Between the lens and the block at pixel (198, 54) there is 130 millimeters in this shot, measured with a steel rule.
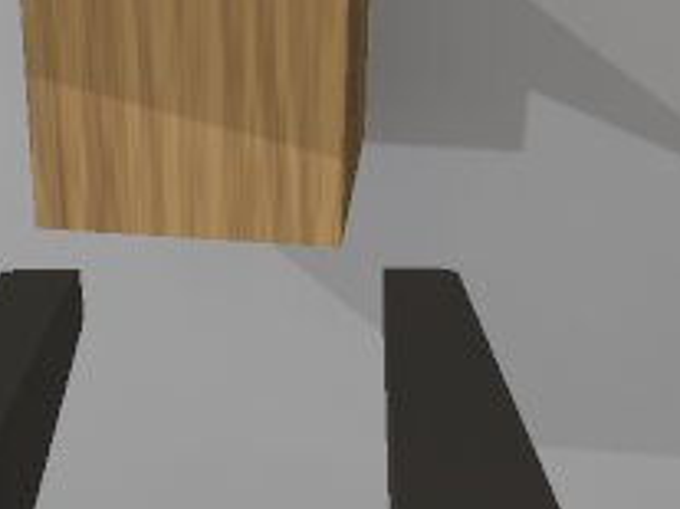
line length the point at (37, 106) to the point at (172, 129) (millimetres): 15
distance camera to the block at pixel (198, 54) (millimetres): 130
